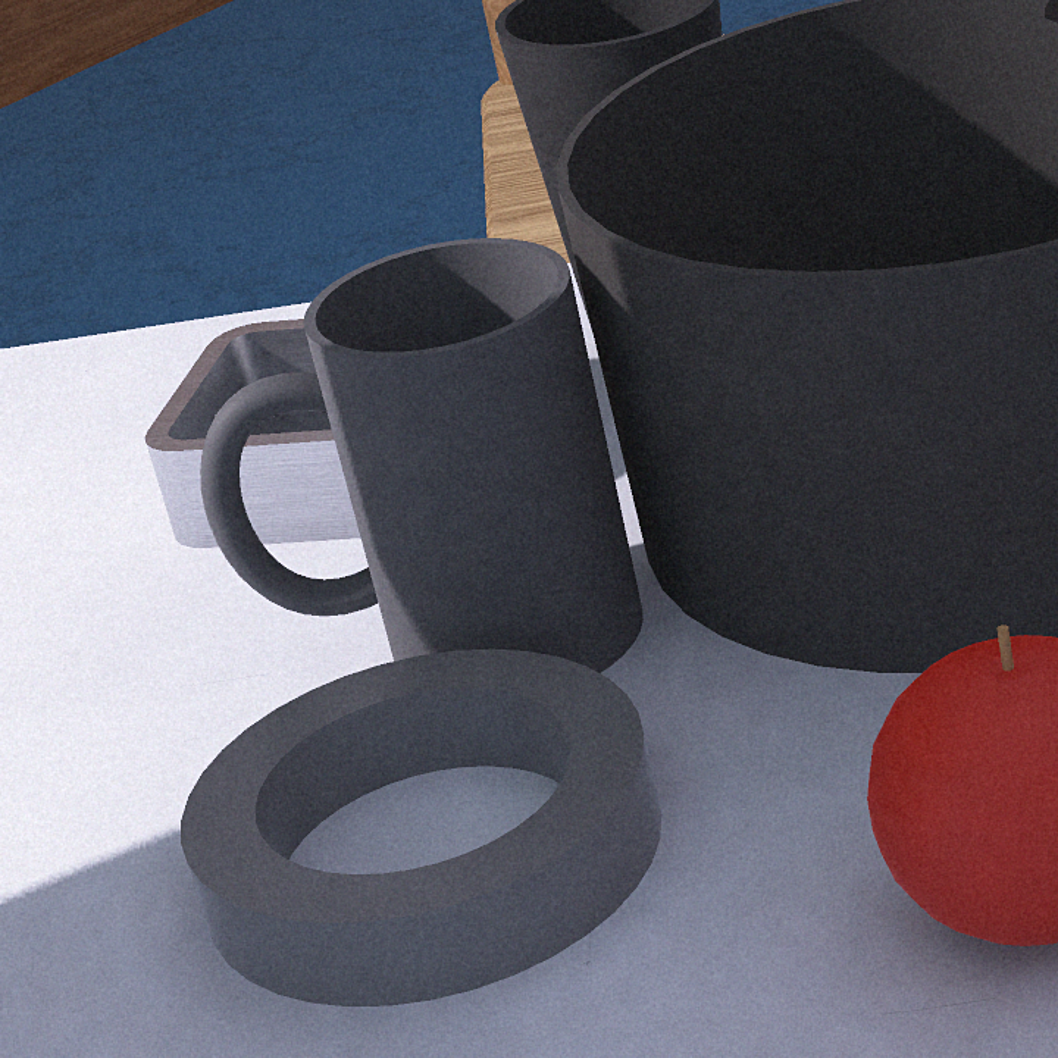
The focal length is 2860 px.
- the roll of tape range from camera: 63.6 centimeters
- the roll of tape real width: 10.8 centimeters
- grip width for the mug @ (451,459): 10.5 centimeters
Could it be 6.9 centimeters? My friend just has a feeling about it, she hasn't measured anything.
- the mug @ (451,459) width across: 10.5 centimeters
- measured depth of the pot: 69 centimeters
